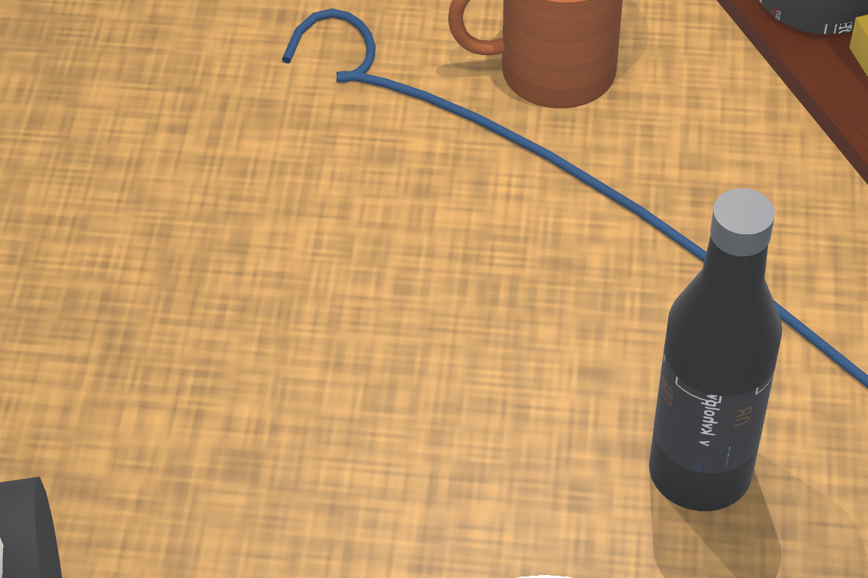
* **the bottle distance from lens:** 1058 millimeters
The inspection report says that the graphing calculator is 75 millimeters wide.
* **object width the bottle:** 58 millimeters
